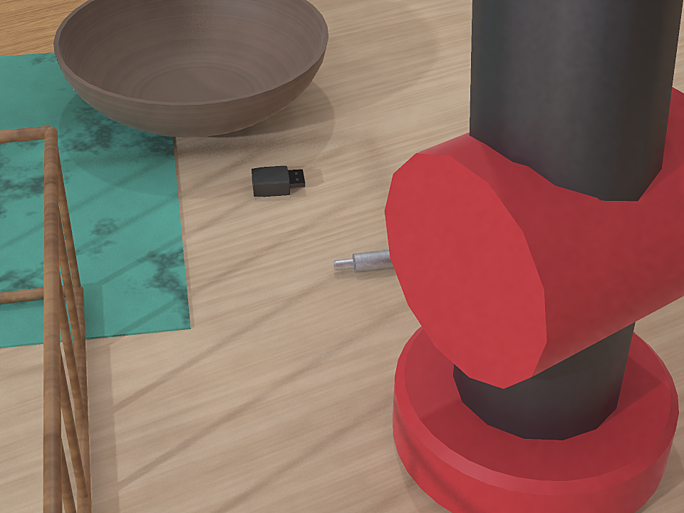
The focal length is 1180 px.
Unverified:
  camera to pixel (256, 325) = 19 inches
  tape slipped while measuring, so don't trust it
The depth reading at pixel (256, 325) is 23.2 inches.
